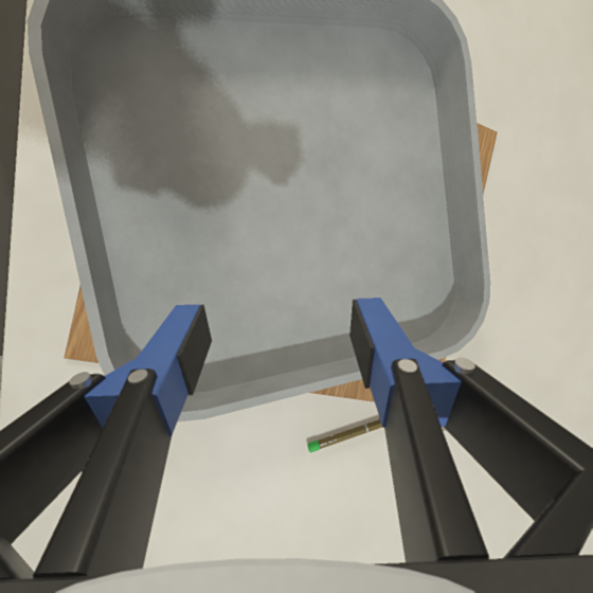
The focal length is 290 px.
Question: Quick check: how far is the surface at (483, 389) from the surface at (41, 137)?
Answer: 11.8 in

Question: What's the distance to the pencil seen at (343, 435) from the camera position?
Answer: 10.6 in

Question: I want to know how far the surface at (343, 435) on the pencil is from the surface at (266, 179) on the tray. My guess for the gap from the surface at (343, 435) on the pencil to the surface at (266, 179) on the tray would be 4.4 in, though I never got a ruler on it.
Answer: 9.4 in

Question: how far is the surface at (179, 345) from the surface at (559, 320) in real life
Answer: 16.5 in

